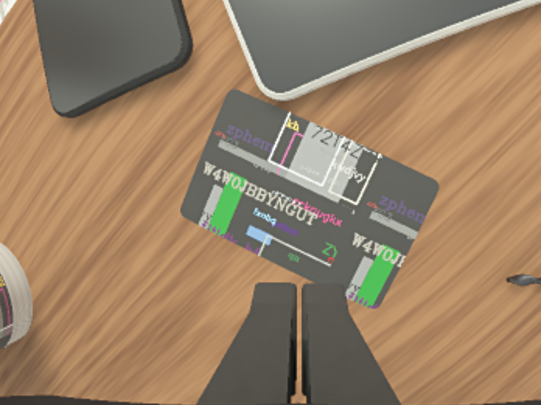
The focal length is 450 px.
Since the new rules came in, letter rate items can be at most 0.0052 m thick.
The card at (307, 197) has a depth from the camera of 0.162 m.
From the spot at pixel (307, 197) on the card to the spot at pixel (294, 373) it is 0.094 m.
